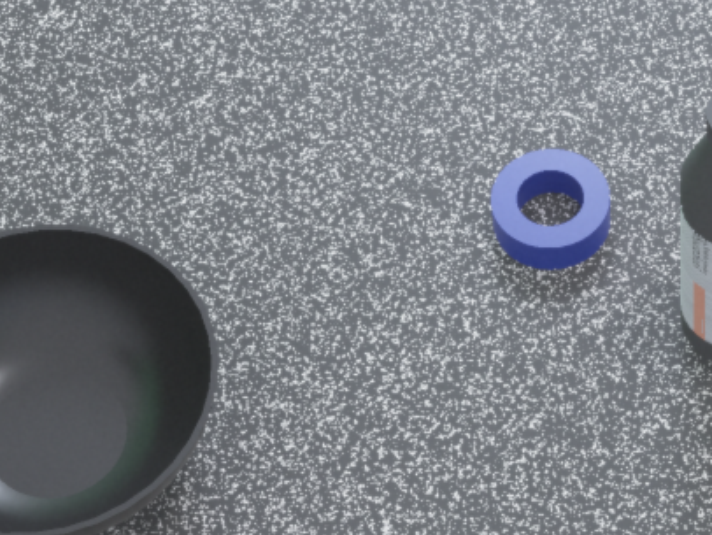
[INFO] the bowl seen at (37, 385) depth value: 4.7 feet.
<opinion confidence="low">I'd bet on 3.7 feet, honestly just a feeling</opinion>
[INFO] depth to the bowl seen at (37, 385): 4.7 feet.
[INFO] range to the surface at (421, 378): 4.7 feet.
